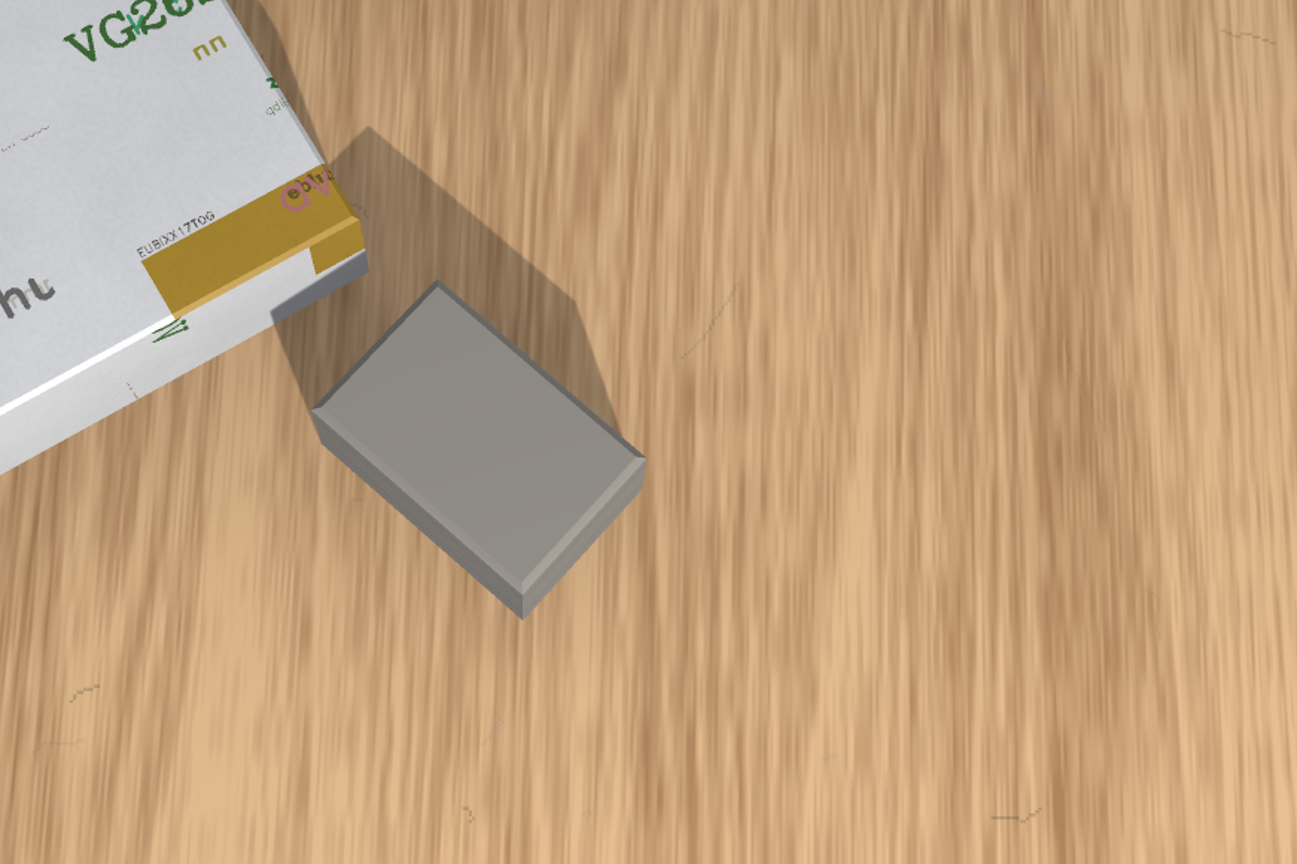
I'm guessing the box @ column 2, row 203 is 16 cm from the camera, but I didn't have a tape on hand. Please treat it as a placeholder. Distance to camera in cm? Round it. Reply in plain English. The camera is 40 cm from the box @ column 2, row 203.
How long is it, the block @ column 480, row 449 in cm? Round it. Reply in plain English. Around 4 cm long.
